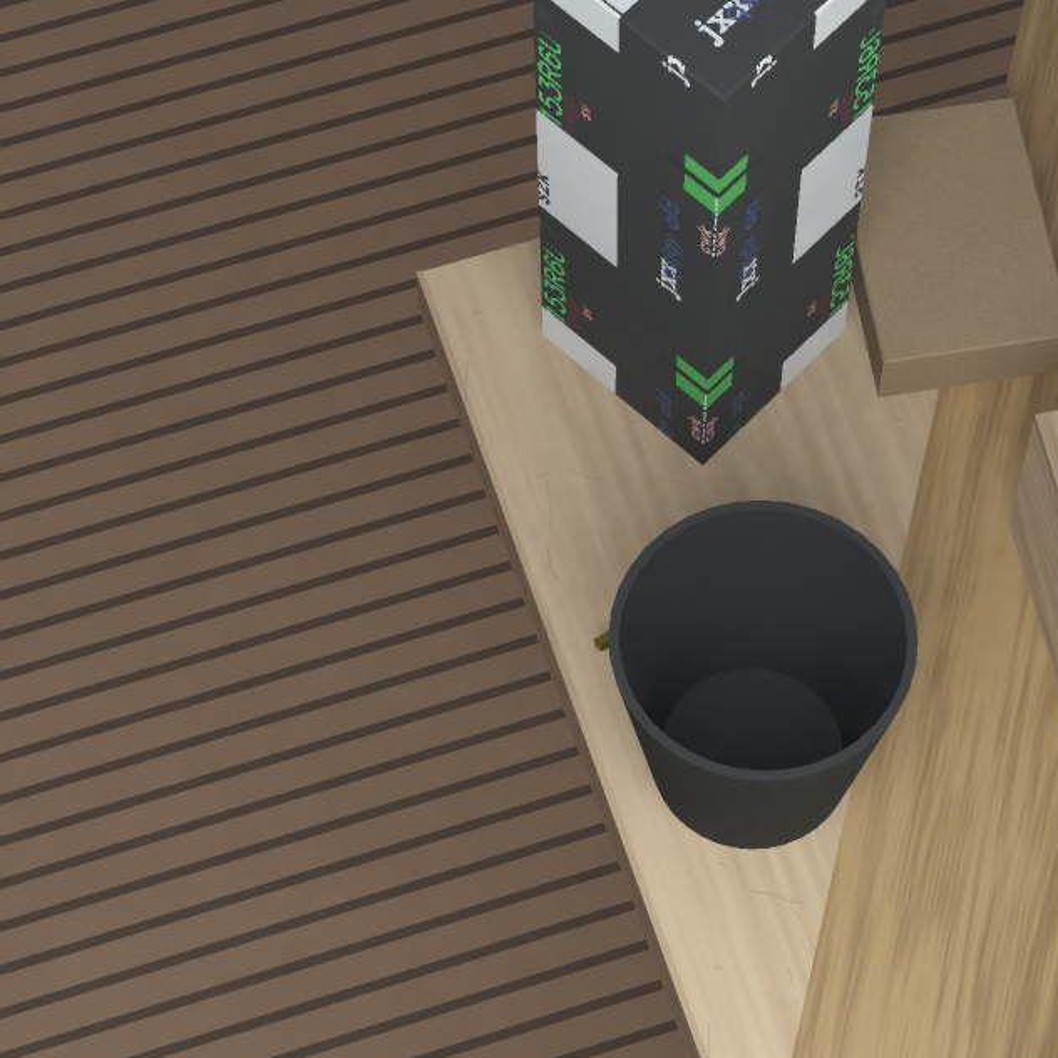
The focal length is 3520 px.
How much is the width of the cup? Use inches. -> The cup measures 3.4 inches across.
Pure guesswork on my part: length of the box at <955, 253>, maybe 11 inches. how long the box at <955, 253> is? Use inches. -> Along its longest axis, the box at <955, 253> measures 3.6 inches.
